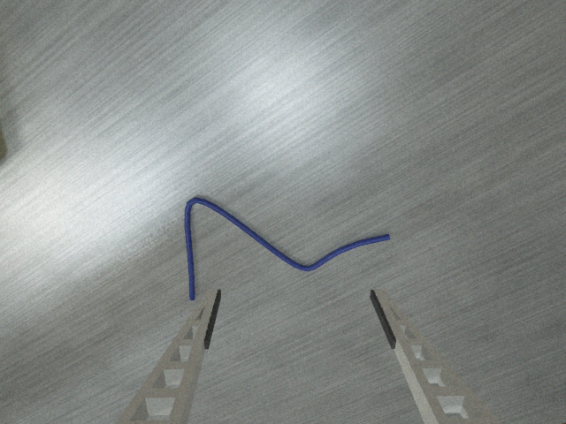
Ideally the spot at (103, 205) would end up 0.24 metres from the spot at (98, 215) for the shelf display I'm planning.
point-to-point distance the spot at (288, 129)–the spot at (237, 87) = 0.032 metres.
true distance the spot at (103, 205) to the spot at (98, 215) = 0.008 metres.
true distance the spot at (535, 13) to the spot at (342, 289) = 0.168 metres.
